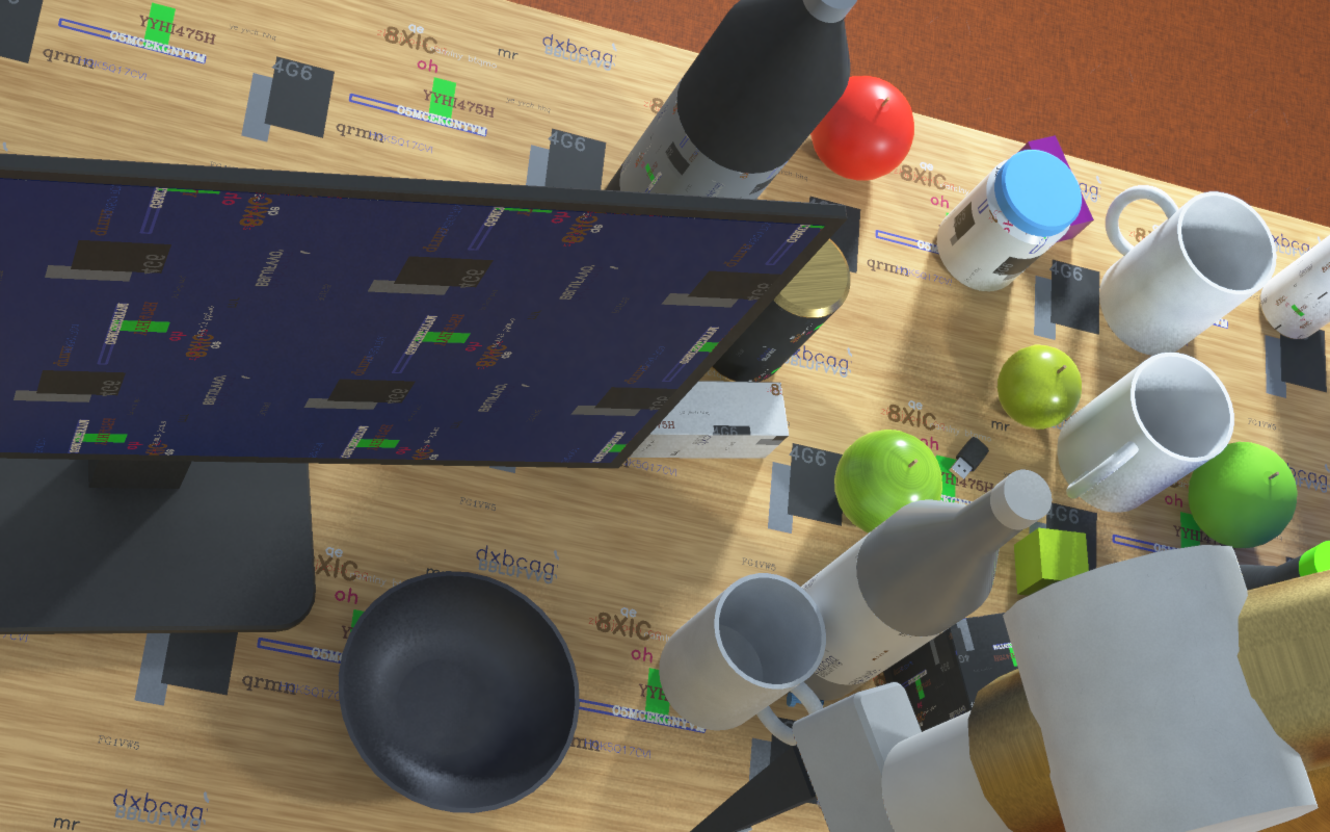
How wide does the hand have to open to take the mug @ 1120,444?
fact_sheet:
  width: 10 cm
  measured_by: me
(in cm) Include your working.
True size ≈ 10.0 cm, as given
There's nothing to calculate: the width is 10.0 cm.
